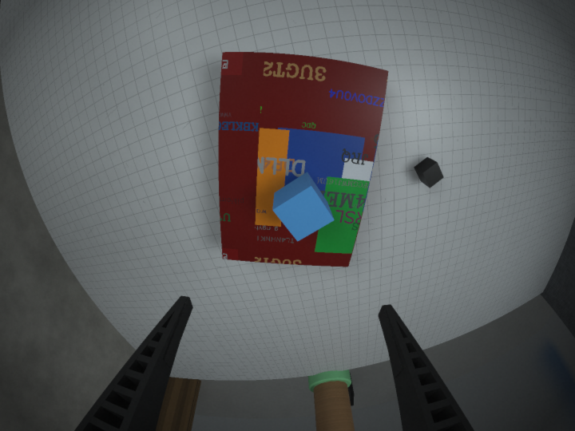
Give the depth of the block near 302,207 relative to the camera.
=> It's roughly 0.172 m from the lens.
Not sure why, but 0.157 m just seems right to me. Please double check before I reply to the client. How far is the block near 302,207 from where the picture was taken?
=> That's 0.172 m.
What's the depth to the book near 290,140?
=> Approximately 0.182 m.
